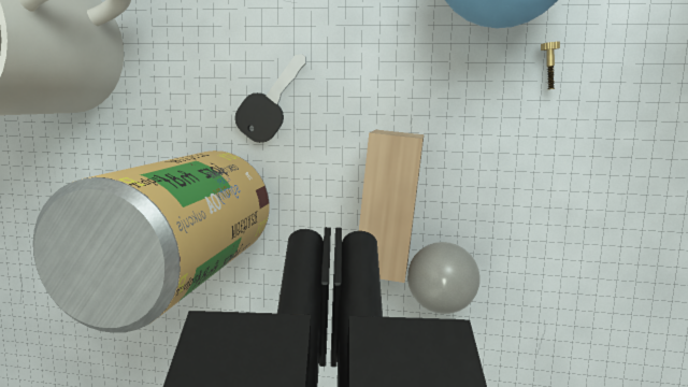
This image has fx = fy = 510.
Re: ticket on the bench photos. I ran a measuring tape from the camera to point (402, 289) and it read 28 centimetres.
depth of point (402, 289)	28 centimetres.
